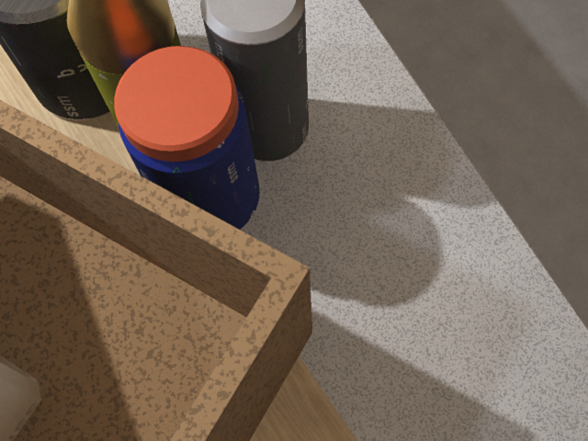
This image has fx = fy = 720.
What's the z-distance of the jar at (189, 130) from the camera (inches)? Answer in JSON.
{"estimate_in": 13.5}
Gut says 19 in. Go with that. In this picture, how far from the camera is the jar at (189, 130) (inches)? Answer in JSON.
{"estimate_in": 13.5}
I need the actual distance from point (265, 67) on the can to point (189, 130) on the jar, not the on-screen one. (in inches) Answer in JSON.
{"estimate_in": 2.3}
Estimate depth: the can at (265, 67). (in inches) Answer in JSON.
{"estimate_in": 14.6}
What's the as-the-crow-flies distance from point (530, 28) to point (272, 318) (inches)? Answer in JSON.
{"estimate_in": 45.6}
